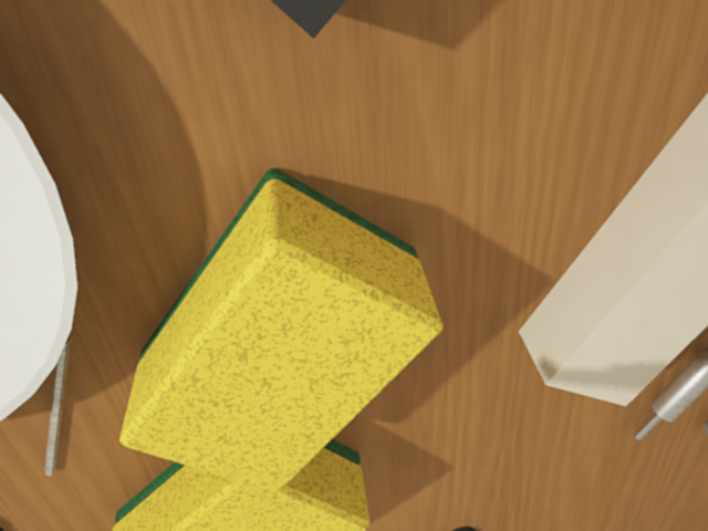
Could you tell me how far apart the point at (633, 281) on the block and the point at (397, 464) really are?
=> 13.7 centimeters
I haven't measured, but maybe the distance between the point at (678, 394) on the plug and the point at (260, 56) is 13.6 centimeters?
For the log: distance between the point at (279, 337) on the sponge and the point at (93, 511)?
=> 16.5 centimeters
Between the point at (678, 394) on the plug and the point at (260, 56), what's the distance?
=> 21.5 centimeters
